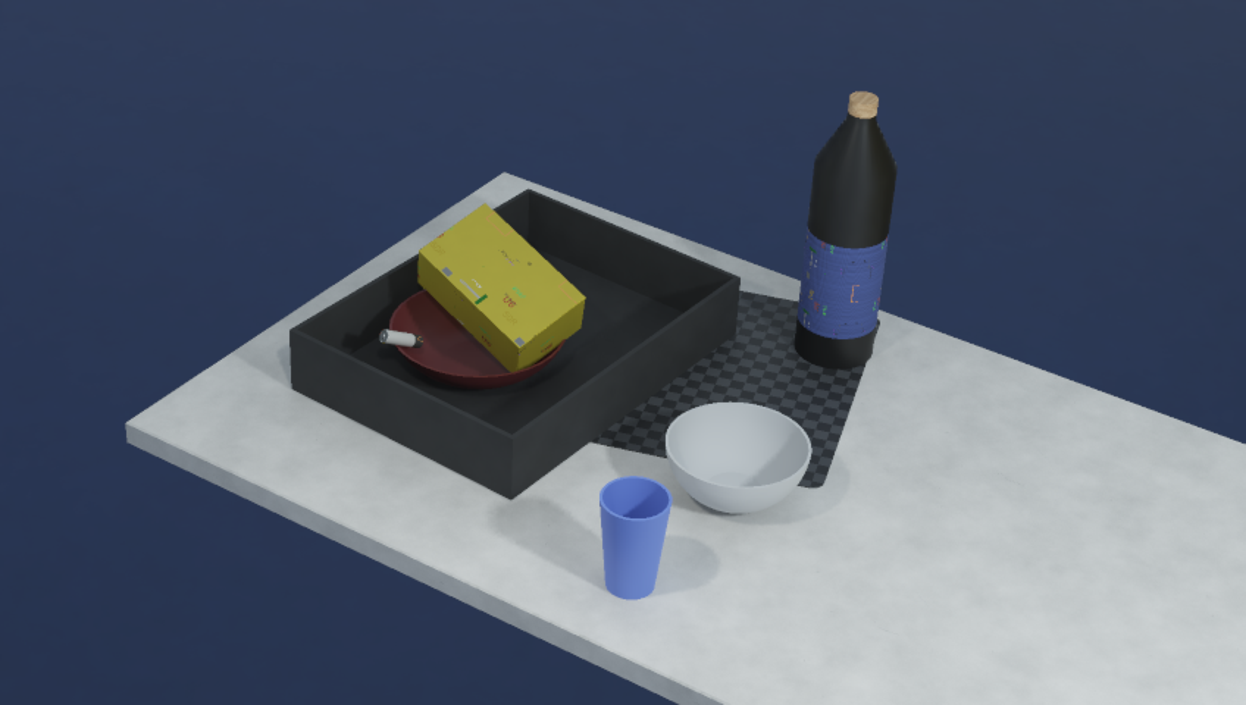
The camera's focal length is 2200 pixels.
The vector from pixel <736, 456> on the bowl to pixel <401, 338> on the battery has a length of 0.38 m.
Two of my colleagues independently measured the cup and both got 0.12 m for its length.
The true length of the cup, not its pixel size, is 0.12 m.
